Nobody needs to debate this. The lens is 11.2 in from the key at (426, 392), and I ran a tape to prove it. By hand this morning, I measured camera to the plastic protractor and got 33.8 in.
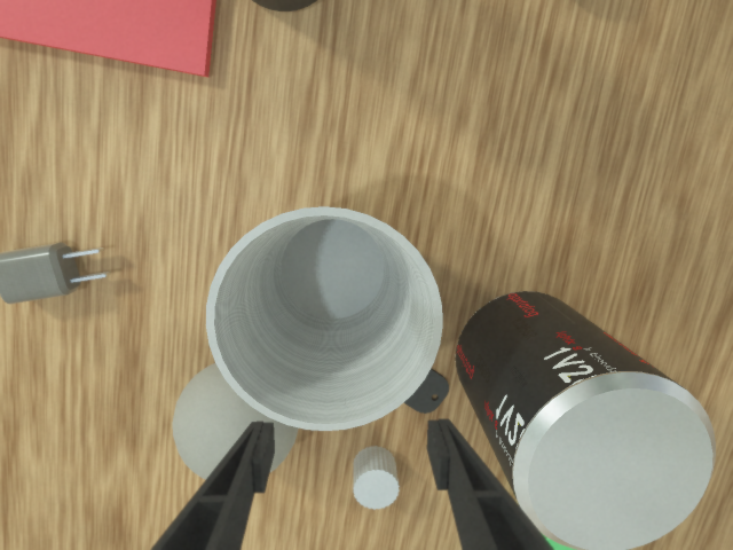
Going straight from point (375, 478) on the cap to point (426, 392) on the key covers 2.1 in.
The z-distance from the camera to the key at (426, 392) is 11.2 in.
